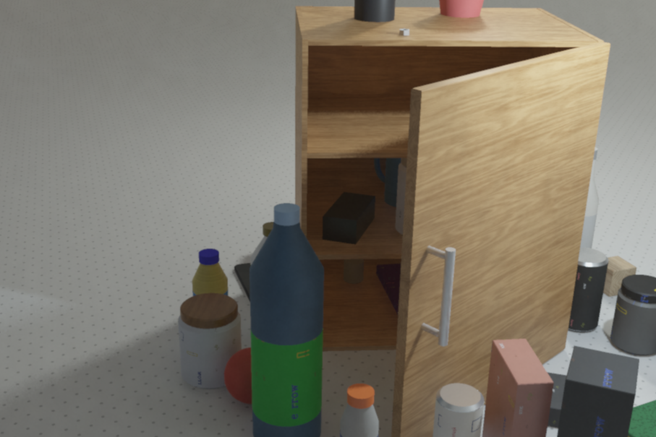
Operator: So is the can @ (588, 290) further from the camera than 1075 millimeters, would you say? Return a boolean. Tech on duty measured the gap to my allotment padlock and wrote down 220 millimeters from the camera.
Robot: true
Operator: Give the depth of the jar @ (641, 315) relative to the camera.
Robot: 1237 millimeters
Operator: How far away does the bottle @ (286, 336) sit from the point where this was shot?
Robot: 978 millimeters
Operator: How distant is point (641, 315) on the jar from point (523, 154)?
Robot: 382 millimeters
